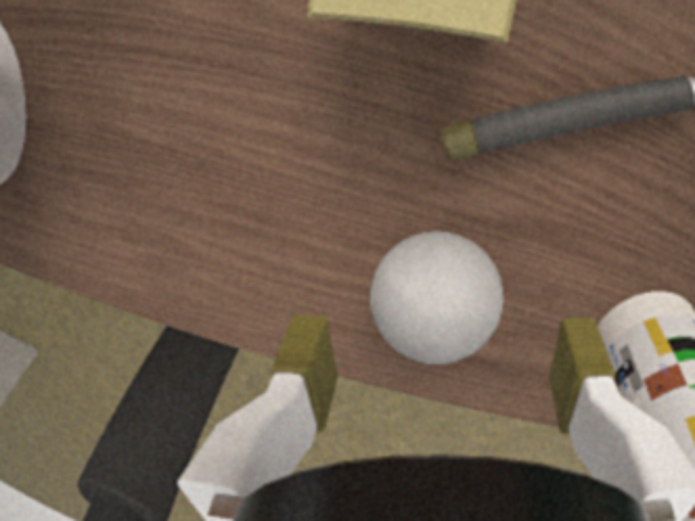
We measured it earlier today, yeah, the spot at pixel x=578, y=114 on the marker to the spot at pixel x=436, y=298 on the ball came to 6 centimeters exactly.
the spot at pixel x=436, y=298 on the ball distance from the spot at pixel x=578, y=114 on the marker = 6 centimeters
